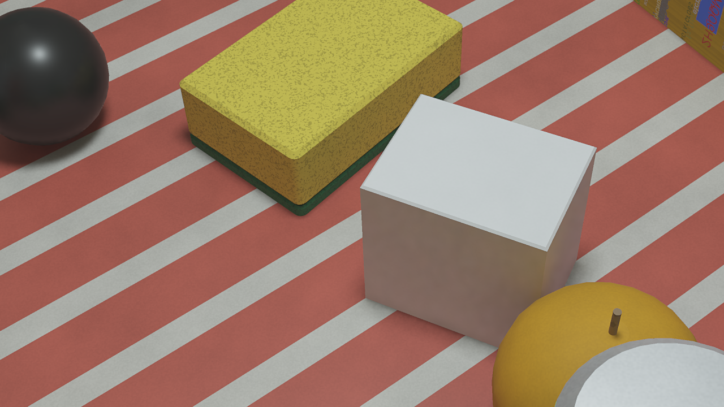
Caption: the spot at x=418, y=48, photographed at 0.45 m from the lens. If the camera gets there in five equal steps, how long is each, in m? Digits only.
0.09
